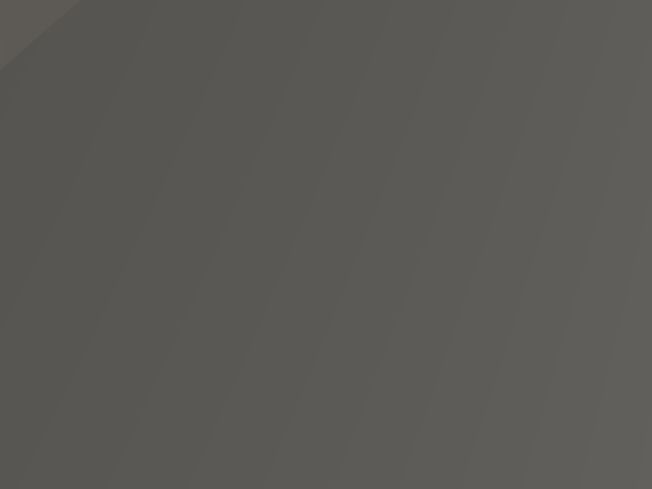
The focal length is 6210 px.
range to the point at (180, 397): 0.9 m.
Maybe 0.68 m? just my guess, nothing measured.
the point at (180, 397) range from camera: 0.9 m.
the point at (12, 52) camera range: 0.8 m.
